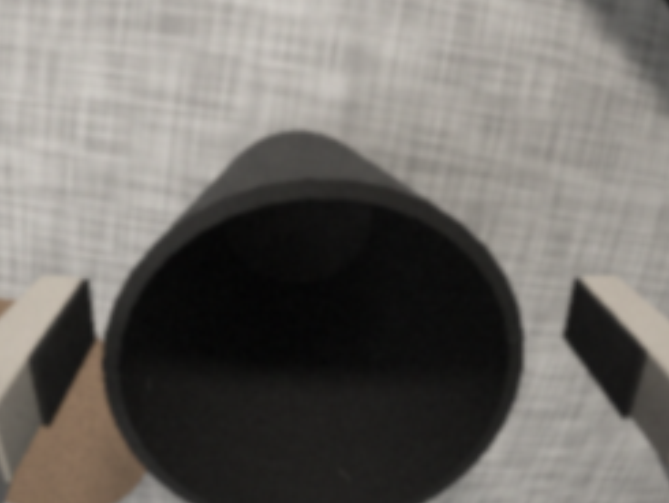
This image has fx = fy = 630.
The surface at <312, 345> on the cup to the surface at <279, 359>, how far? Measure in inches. 0.4 inches
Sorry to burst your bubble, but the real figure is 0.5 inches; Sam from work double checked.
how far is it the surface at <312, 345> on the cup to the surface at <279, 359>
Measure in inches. 0.5 inches
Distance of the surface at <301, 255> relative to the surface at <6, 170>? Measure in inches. 4.5 inches
